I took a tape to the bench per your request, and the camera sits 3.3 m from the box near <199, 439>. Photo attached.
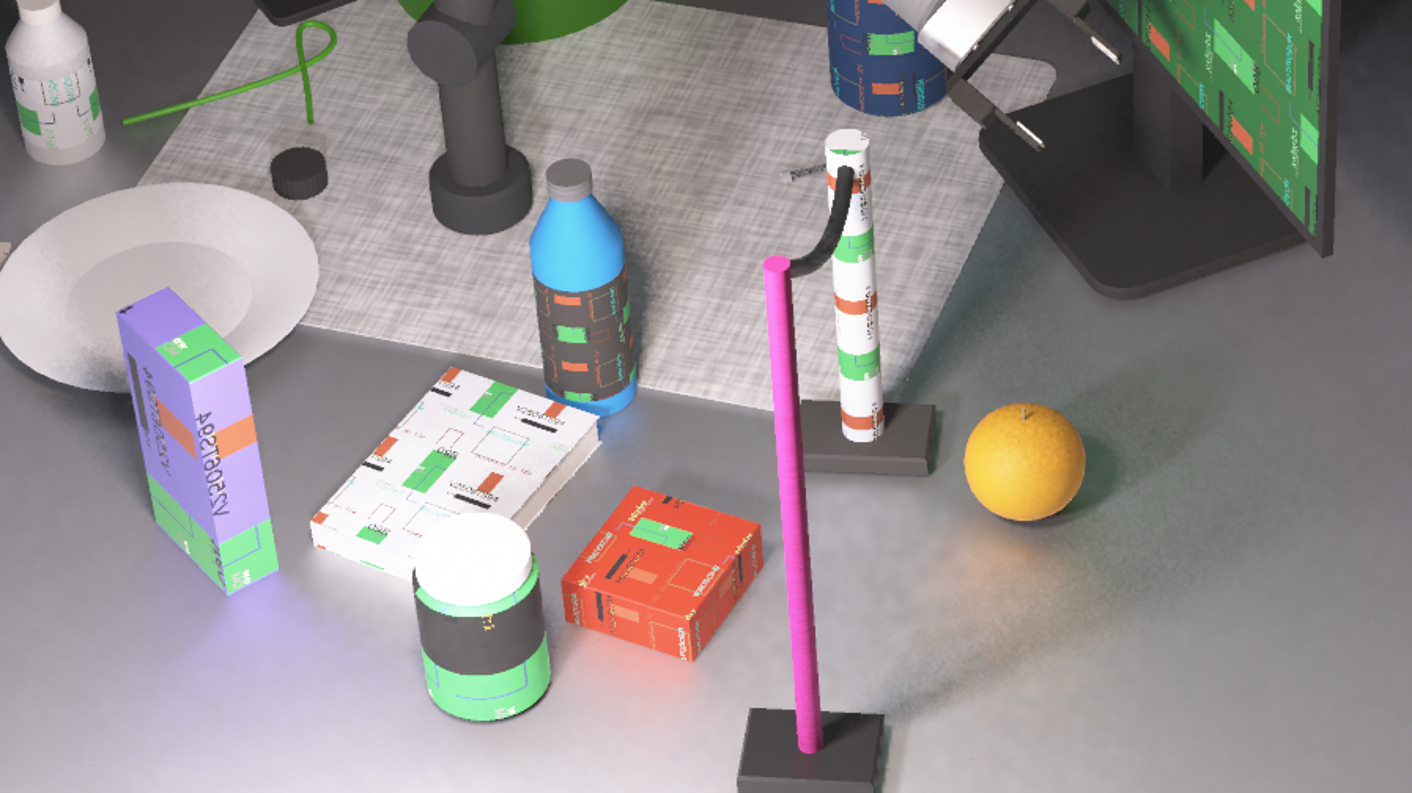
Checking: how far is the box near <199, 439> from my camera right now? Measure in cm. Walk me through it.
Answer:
Distance = 330.0 cm (your figure)
Answer: 330.0 cm
